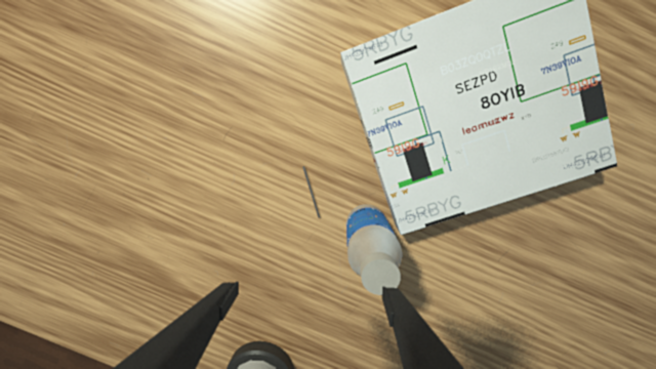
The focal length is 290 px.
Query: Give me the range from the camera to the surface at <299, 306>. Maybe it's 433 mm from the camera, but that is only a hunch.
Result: 372 mm
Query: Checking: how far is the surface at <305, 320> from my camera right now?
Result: 375 mm
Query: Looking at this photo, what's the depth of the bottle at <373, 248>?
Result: 237 mm
